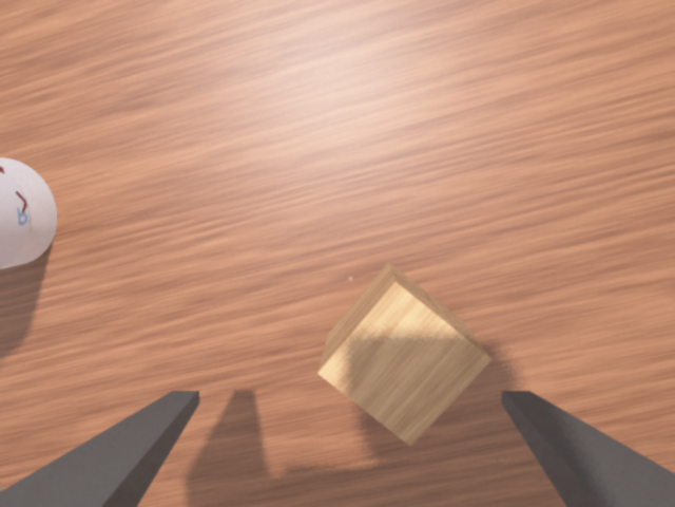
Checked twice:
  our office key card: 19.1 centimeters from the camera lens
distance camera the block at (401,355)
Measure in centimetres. 13.7 centimeters.
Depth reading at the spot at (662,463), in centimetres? 17.7 centimeters.
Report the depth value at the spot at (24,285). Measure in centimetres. 18.4 centimeters.
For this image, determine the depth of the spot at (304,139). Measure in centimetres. 16.8 centimeters.
